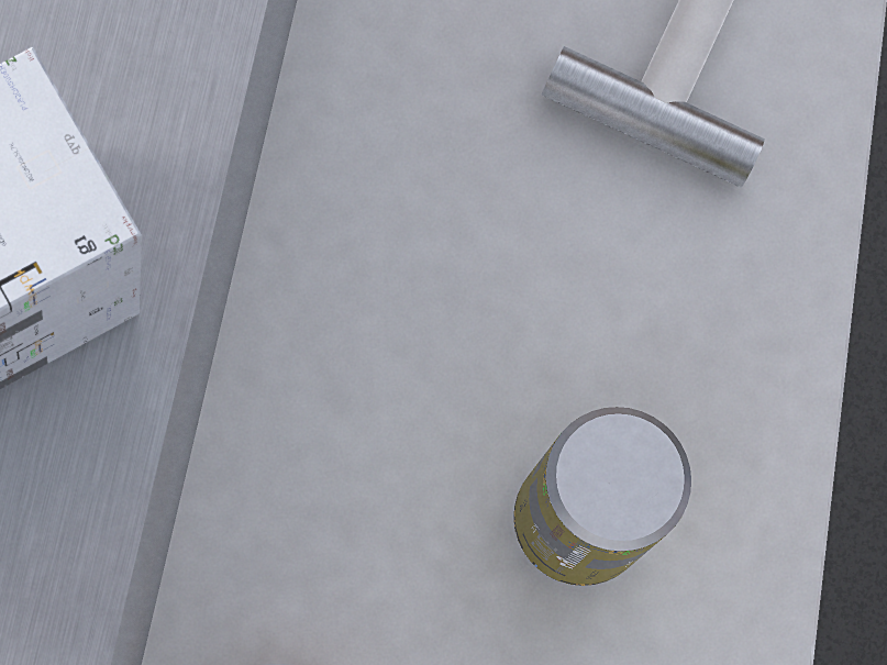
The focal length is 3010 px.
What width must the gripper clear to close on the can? 0.06m
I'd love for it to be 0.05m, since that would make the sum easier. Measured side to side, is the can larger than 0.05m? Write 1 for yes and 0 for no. 1
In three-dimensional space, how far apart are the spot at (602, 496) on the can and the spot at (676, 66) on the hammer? 0.26m
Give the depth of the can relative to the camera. 1.35m
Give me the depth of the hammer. 1.5m
